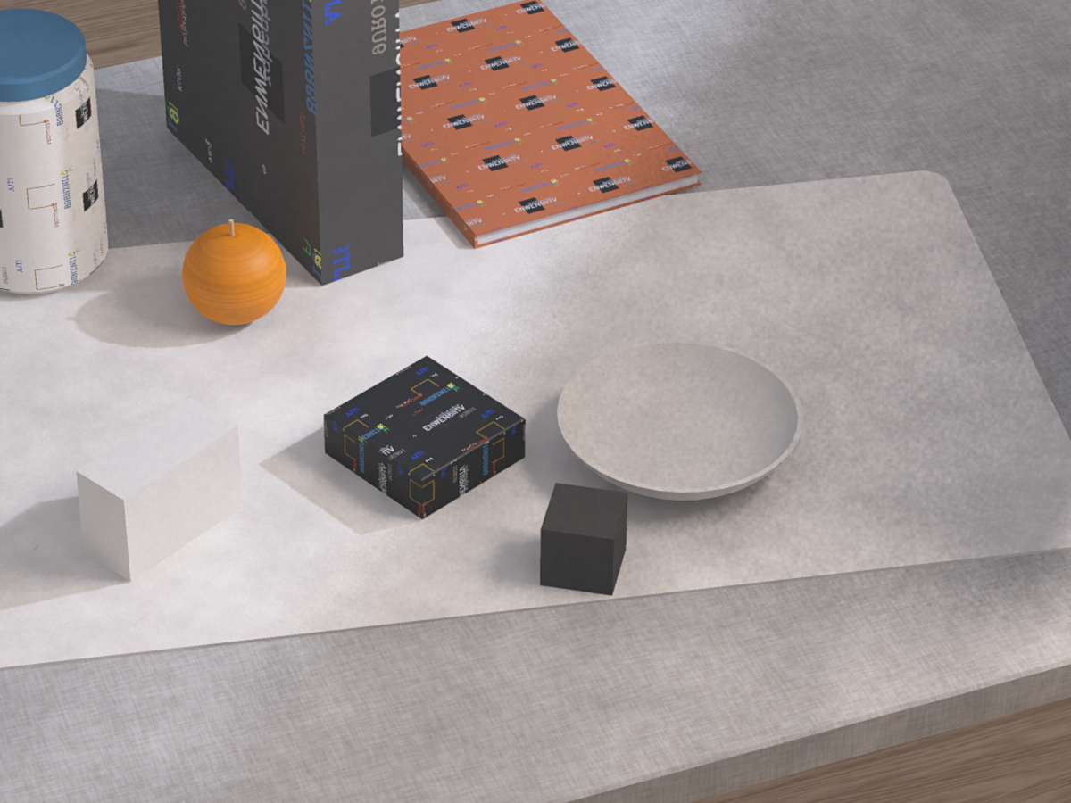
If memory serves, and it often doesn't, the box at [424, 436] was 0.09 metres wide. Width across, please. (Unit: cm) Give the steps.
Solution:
Depth ≈ 192.7 cm
Endpoints: (358, 476), (489, 396)
Apparent span = √((489 - 358)² + (476 - 396)²) = 153 px
Focal length ≈ 3520 px
True span = depth · apparent span / focal length = 192.7 · 153 / 3520 = 8.4 cm
